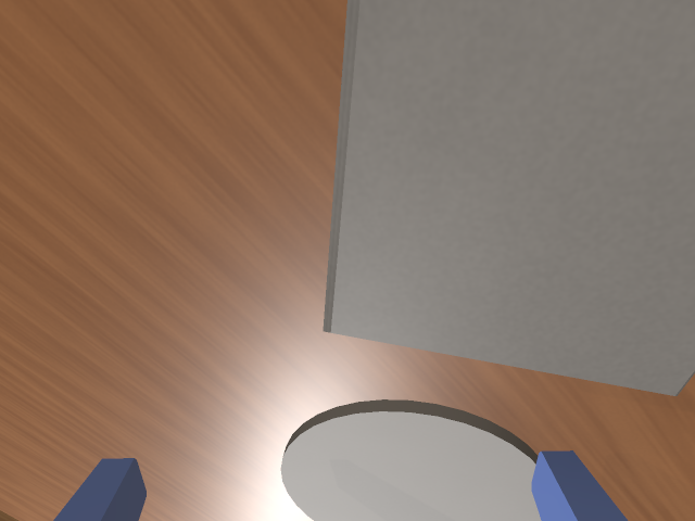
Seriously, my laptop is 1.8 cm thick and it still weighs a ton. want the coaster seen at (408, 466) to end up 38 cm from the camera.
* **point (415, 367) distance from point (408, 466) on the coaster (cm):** 3.9
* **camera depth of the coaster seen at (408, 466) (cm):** 14.8
